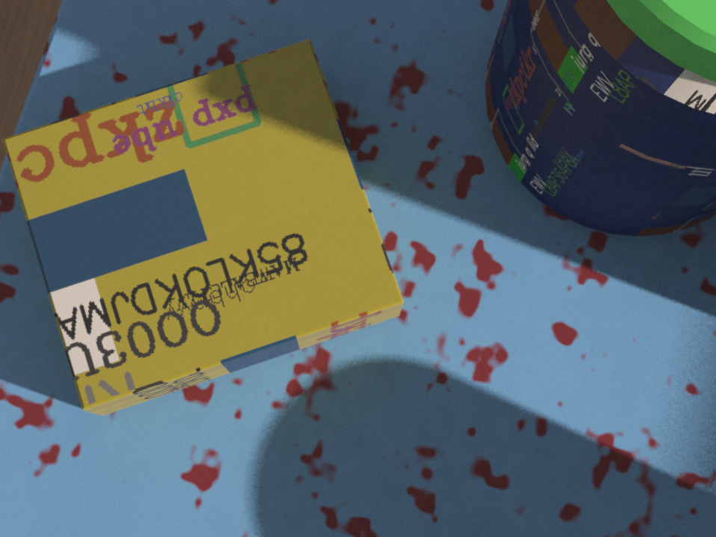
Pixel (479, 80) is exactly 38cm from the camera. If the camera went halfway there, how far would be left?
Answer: 19cm
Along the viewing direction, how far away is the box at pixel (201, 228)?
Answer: about 33.9cm
